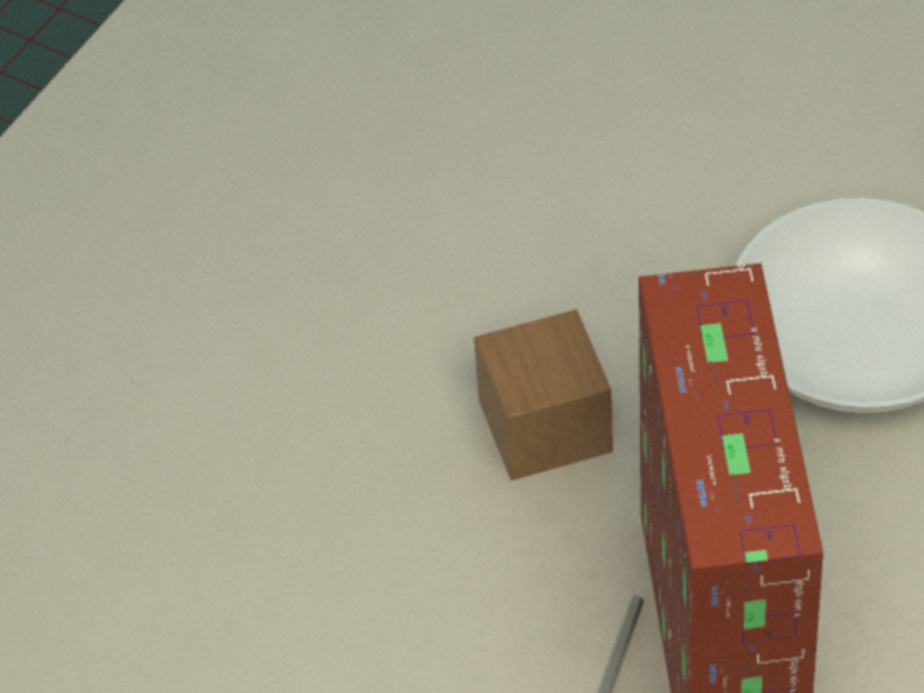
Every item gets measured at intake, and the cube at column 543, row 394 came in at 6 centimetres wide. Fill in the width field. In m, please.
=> 0.06 metres, going by the figure you gave.
